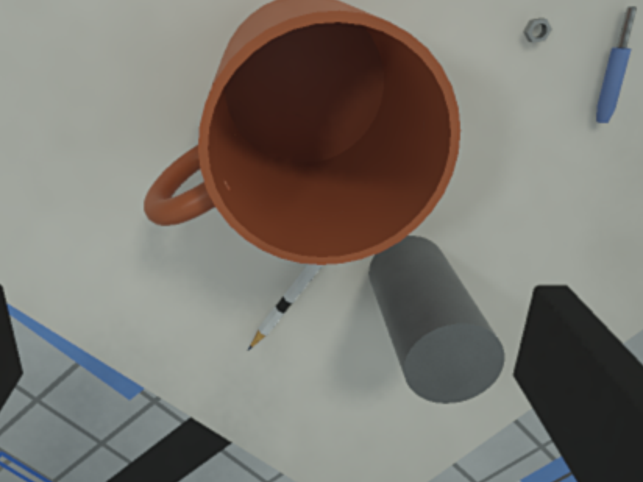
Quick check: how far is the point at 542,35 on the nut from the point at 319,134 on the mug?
11 centimetres
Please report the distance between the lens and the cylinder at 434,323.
23.5 centimetres
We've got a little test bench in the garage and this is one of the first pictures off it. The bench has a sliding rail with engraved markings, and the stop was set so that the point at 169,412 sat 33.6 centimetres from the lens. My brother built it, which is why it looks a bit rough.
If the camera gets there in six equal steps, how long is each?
5.6 centimetres
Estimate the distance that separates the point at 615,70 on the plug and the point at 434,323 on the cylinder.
14.3 centimetres
